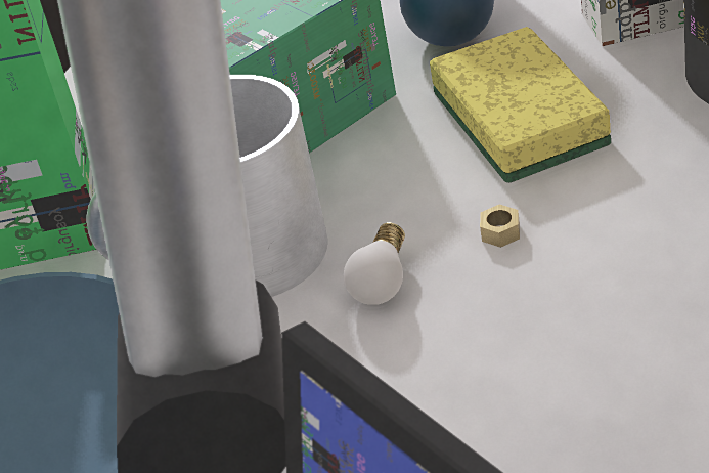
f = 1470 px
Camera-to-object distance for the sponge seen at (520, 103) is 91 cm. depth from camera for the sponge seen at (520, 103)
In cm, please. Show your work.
Distance = 91.0 cm (from the question)
Answer: 91.0 cm
